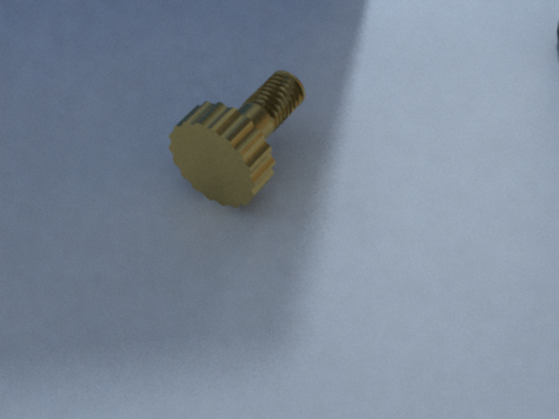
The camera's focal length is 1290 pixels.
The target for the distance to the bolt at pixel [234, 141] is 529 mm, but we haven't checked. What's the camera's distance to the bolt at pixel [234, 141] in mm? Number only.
452
